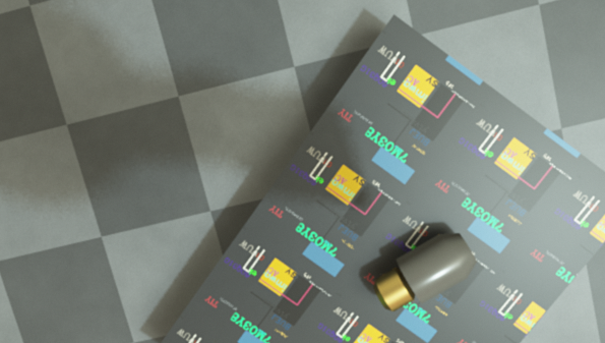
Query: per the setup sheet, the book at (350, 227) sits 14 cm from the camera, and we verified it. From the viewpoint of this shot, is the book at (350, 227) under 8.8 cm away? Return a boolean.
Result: false
